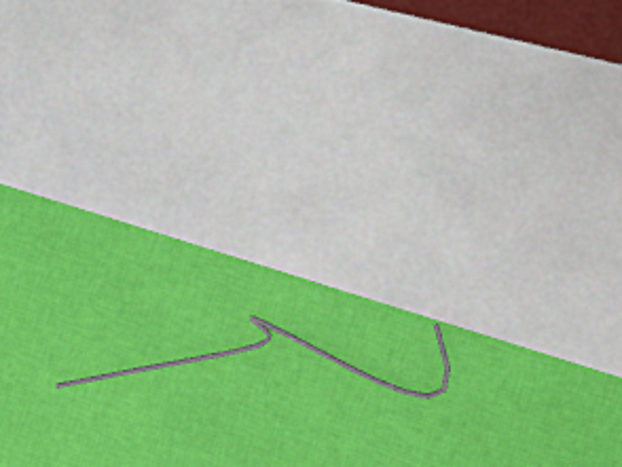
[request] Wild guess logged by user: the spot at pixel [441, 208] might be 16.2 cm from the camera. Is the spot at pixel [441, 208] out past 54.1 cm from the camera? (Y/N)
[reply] N
